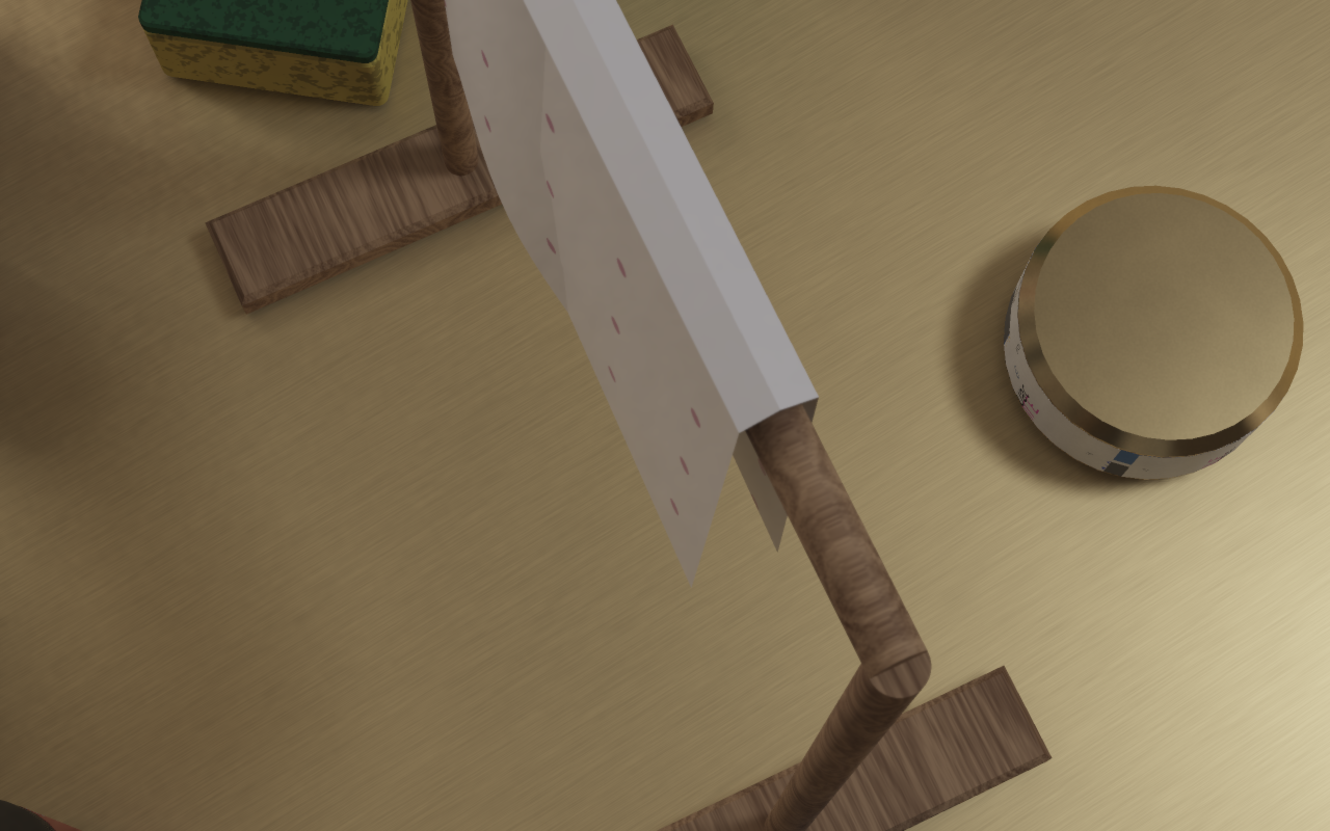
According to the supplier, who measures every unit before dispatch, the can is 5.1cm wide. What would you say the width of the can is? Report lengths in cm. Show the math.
True span ≈ 5.1 cm (from the question)
Answer: 5.1 cm
